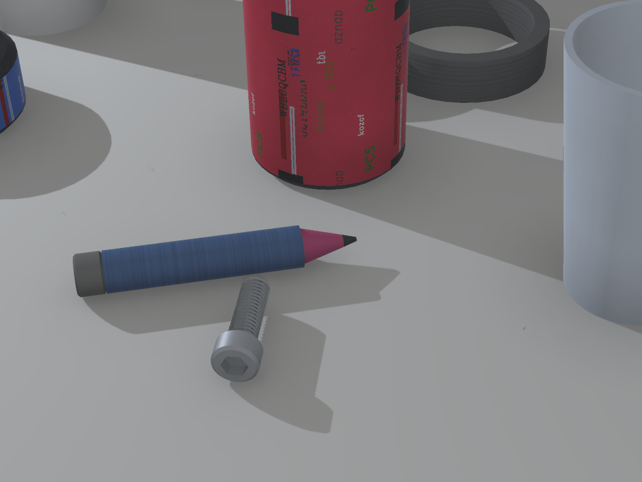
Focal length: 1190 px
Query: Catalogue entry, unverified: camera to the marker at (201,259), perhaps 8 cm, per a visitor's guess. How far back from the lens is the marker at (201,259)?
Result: 49 cm.
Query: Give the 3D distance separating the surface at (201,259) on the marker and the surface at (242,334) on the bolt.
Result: 5 cm.
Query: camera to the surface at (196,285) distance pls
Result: 49 cm.
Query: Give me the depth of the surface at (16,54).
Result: 59 cm.
